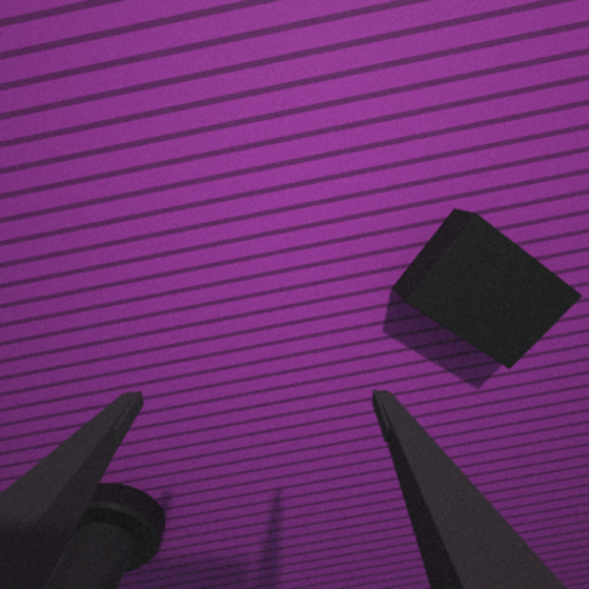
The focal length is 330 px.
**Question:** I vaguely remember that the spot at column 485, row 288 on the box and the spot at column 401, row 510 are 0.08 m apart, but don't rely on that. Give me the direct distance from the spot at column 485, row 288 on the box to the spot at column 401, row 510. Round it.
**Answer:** around 0.23 m

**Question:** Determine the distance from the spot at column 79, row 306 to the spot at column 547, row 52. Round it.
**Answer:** around 0.32 m

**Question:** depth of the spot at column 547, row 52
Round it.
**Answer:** around 0.18 m

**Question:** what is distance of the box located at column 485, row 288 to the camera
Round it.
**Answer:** around 0.2 m

